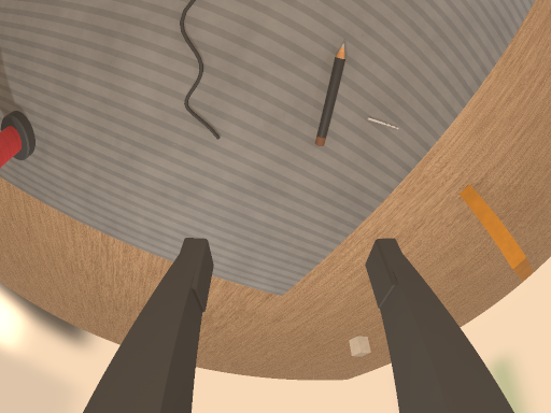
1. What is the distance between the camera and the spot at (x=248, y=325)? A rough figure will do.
That's 220 cm.
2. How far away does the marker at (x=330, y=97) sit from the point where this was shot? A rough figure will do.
25 cm from the camera.
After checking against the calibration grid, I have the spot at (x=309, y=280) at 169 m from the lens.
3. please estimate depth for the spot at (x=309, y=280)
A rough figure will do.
It looks closer to 169 cm, so I'd double-check that 169 m.
